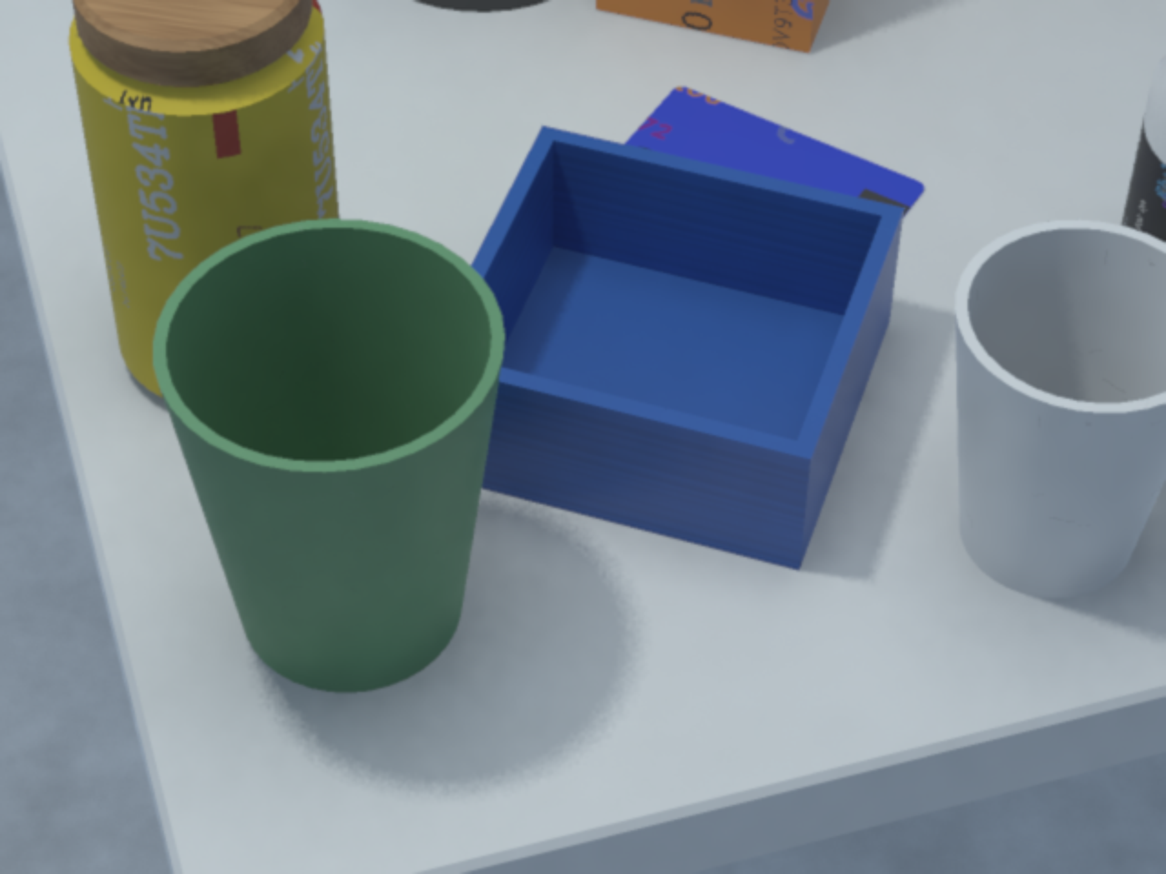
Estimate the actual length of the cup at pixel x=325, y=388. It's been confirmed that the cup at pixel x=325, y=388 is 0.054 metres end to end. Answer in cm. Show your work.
True size = 5.4 cm (your figure)
No estimate is needed, so the answer is 5.4 cm.
